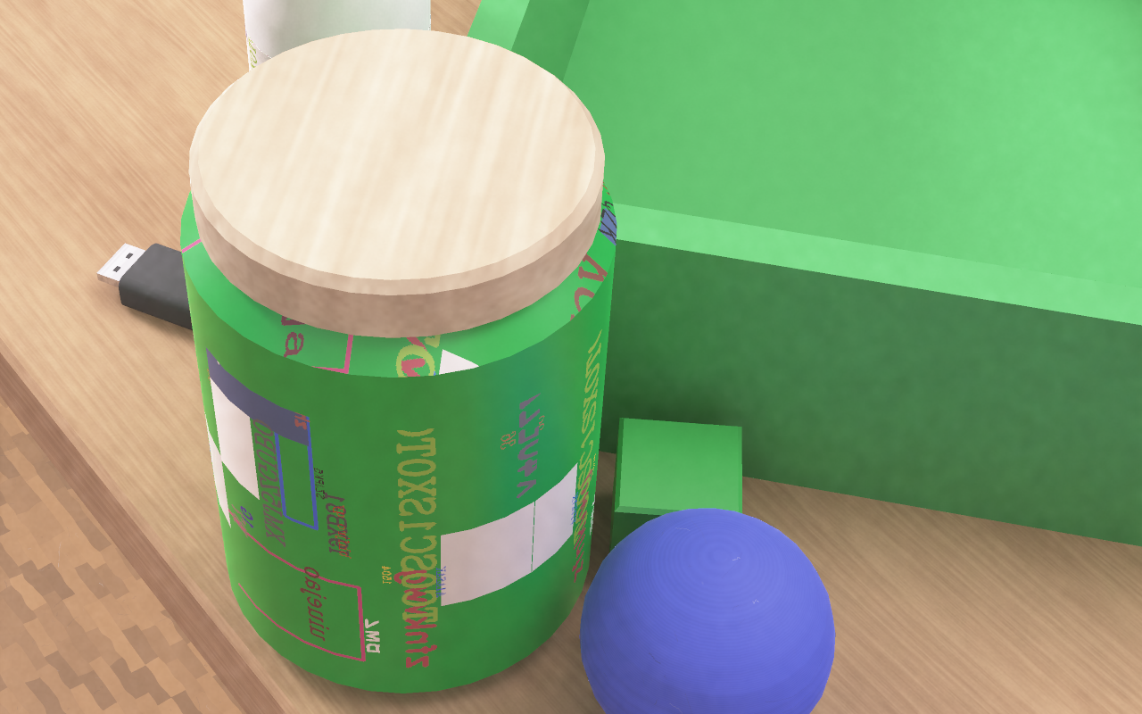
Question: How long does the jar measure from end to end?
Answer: 0.149 metres

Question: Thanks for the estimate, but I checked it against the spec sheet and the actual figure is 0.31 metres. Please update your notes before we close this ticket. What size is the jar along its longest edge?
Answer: 0.31 metres

